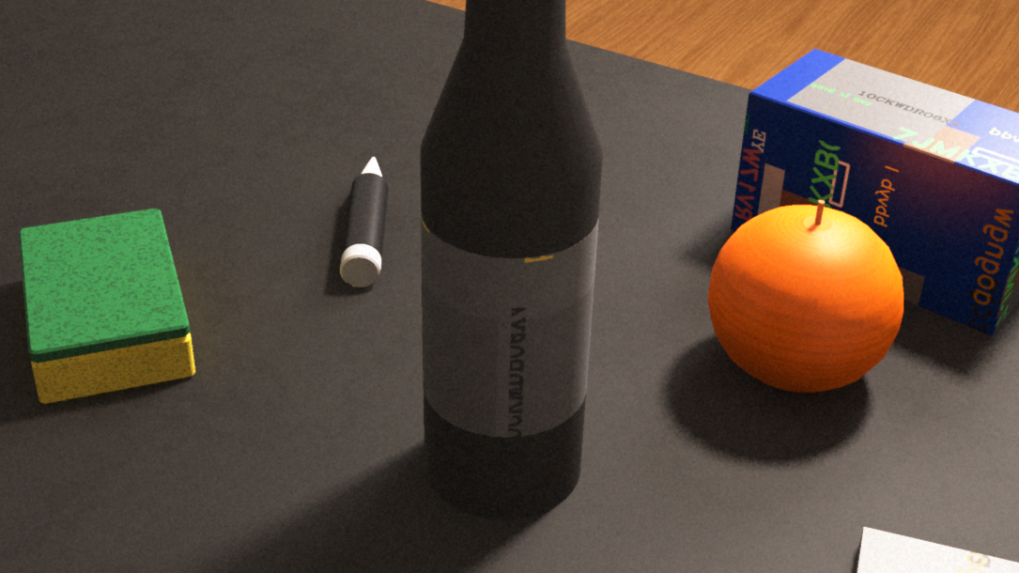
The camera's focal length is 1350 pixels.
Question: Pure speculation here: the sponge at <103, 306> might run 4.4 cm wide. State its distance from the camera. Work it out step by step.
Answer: True size ≈ 6.1 cm
Endpoints: (26, 317), (179, 289)
Size in pixels = sqrt((179 - 26)^2 + (317 - 289)^2) = 156 px
Distance = focal length * true size / size in pixels = 1350 * 6.1 / 156 = 52.8 cm
